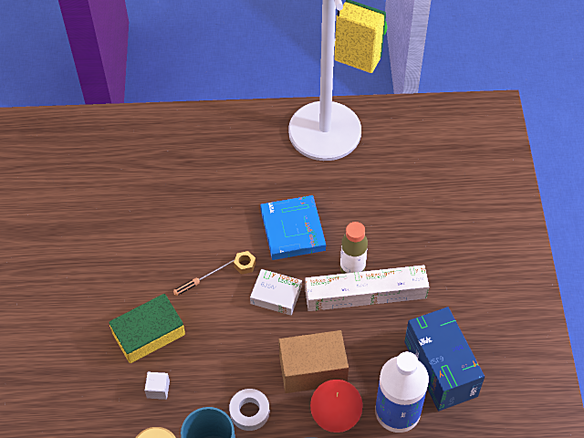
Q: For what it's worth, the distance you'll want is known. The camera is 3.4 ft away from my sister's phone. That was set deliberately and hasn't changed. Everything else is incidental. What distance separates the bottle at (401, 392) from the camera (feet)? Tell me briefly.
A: Close to 5 ft.
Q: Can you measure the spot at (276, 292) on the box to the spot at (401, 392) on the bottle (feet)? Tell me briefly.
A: Close to 1 ft.
